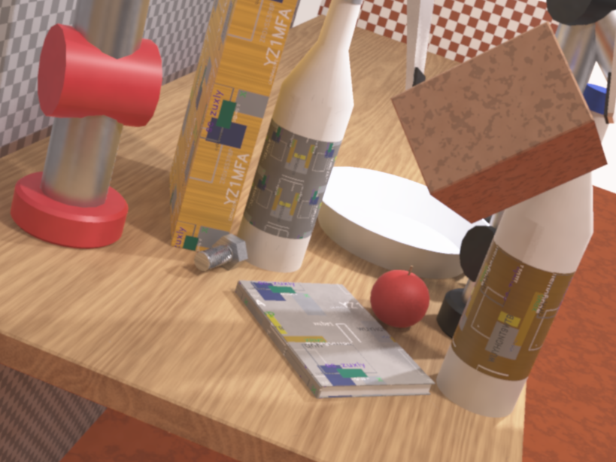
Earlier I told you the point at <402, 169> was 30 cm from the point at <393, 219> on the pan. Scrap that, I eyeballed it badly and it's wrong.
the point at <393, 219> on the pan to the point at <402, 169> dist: 24.9 cm.
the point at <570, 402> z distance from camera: 292.7 cm.
